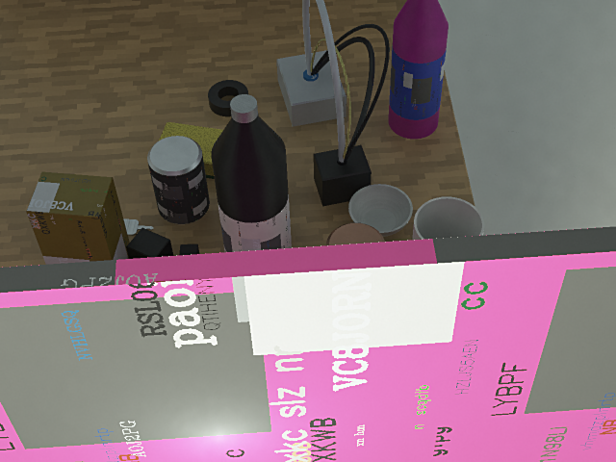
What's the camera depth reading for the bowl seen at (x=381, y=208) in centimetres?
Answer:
141.9
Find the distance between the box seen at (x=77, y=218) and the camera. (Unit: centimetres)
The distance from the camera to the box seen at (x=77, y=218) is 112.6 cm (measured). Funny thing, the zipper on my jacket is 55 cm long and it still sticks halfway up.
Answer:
112.6
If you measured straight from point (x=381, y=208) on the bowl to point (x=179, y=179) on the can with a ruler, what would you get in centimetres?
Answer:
26.6
